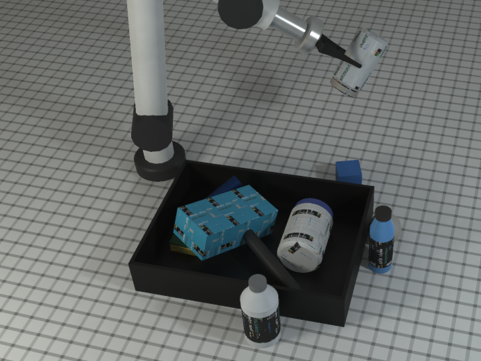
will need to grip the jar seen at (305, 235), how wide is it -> My estimate is 0.08 m.
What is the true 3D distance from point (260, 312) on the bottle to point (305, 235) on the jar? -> About 0.2 m apart.
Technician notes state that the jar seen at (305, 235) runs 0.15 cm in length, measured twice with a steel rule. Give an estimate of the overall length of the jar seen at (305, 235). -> About 0.15 m, going by the photo. Is 0.15 cm a typo?
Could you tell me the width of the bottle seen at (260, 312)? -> 0.06 m or so.
